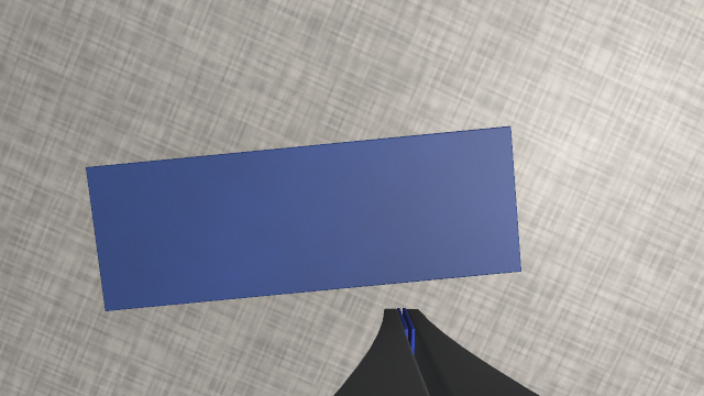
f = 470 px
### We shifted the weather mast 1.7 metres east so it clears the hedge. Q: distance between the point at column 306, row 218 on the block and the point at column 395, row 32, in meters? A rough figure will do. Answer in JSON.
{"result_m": 0.08}

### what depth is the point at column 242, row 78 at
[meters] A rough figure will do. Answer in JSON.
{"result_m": 0.17}

